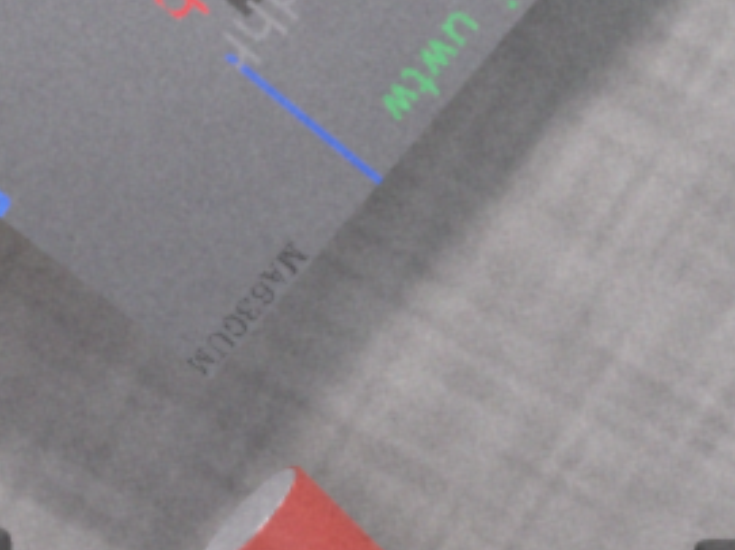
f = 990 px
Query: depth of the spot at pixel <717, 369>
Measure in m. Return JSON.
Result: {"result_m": 0.107}
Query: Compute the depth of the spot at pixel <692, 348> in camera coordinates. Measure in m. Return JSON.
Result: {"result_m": 0.107}
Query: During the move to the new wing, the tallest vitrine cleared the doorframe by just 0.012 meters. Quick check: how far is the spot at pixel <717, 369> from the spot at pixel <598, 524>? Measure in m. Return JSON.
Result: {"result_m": 0.022}
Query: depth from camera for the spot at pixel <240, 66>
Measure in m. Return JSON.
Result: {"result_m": 0.084}
